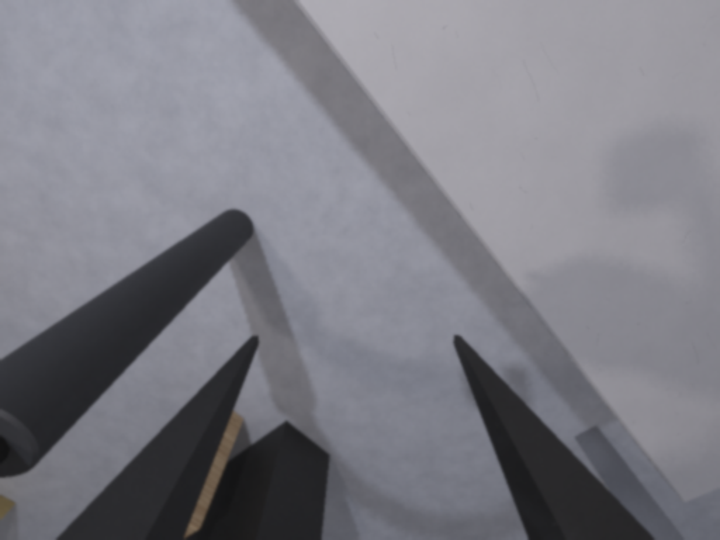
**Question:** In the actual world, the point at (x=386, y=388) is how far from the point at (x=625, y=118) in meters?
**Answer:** 0.976 m

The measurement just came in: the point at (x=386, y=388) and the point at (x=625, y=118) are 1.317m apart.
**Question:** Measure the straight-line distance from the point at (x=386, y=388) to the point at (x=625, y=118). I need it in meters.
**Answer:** 1.317 m

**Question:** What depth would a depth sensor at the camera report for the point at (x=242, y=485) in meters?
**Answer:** 1.363 m

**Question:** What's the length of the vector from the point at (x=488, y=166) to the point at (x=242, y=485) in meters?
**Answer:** 1.521 m

